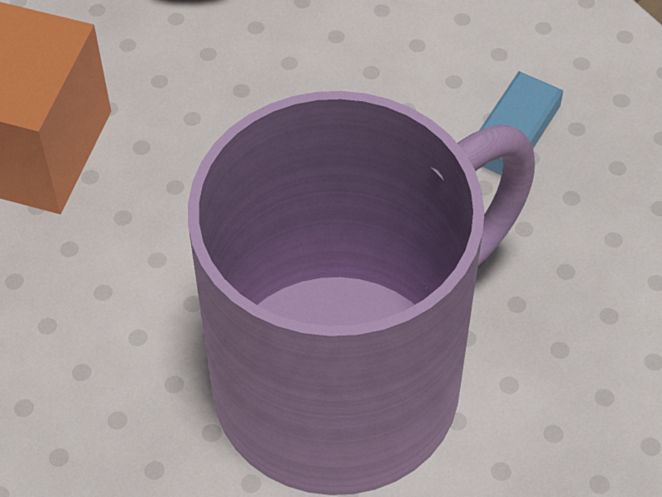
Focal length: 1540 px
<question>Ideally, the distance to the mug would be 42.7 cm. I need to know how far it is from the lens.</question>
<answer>51 cm</answer>
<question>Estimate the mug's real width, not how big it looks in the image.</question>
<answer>8.6 cm</answer>
